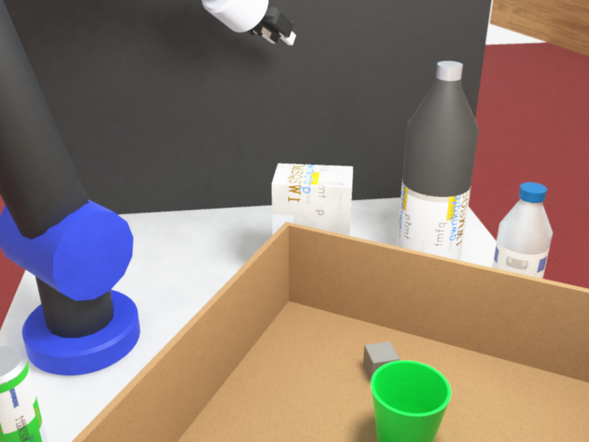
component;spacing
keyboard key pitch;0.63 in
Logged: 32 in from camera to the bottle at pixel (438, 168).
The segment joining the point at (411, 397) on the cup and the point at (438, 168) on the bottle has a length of 11 in.
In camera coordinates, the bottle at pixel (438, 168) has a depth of 32 in.
